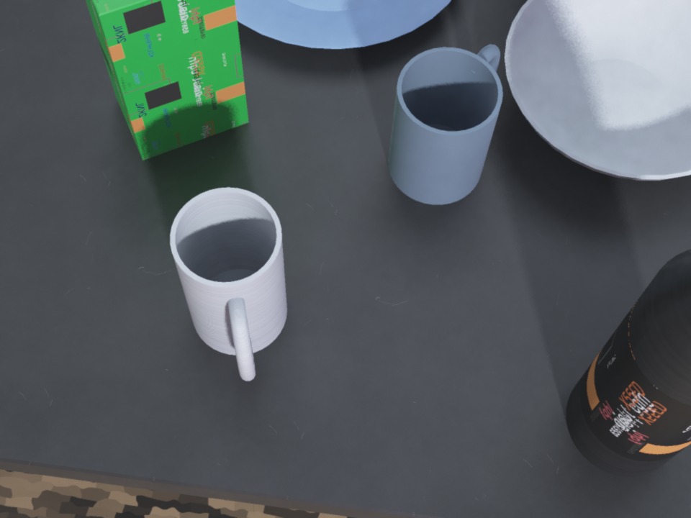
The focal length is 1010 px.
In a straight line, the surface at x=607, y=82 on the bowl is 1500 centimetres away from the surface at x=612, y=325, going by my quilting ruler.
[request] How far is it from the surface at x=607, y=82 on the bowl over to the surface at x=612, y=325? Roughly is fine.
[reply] Roughly 20 centimetres. The 1500 centimetres figure must have the wrong number or unit.
